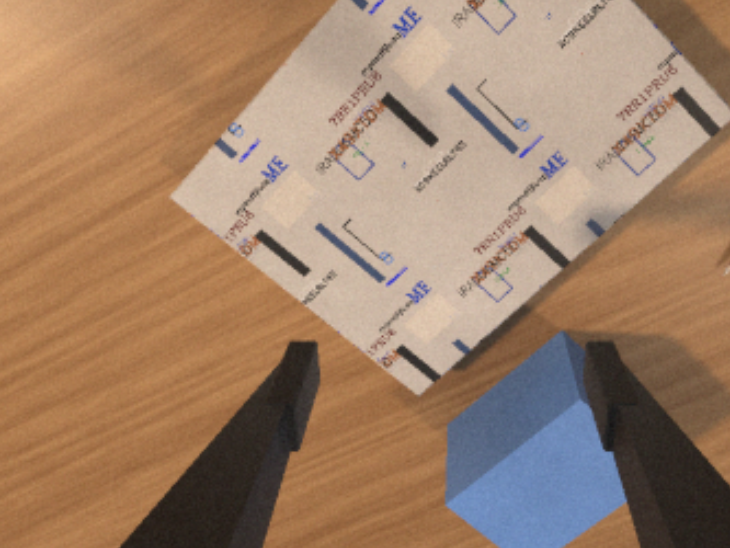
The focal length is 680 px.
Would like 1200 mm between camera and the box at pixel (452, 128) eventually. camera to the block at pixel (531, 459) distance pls 257 mm
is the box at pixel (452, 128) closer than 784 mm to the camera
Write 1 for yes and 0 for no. 1
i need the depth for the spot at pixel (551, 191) 238 mm
